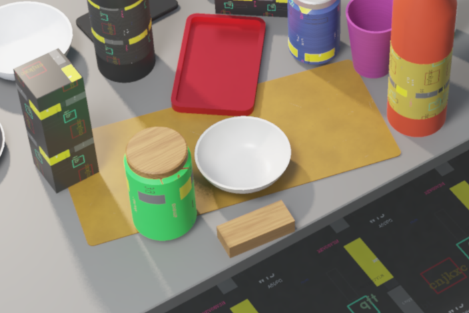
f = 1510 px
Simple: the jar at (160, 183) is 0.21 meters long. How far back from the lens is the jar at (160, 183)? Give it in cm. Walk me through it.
True size = 21.0 cm (your figure)
Edges: (154, 126), (166, 239)
Apparent size = sqrt((166 - 154)^2 + (239 - 126)^2) = 114 px
Distance from the camera = focal length * true size / apparent size = 1510 * 21.0 / 114 = 278.2 cm
